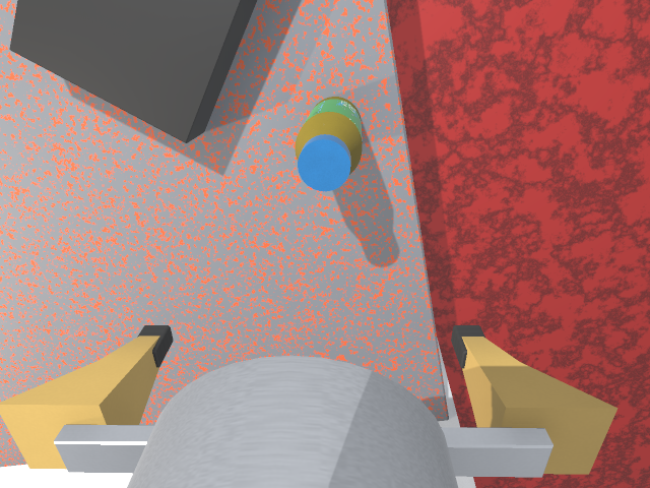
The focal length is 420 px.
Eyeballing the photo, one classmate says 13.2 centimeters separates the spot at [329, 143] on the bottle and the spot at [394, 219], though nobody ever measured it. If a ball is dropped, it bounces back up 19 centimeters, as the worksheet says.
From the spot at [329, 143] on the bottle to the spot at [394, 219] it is 16.6 centimeters.
